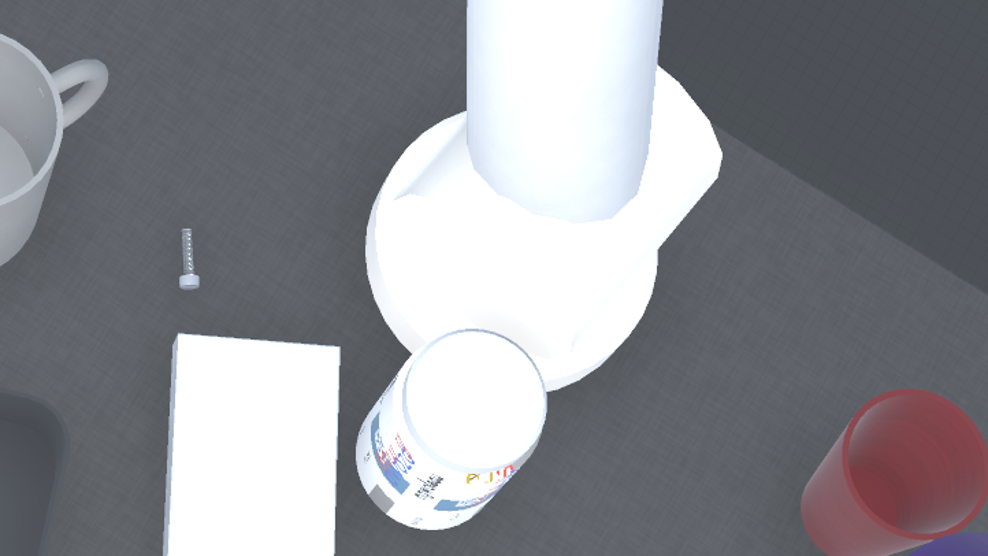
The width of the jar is 7 cm.
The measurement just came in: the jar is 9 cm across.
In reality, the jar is 9 cm wide.
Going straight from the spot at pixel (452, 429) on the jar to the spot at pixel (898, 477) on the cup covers 34 cm.
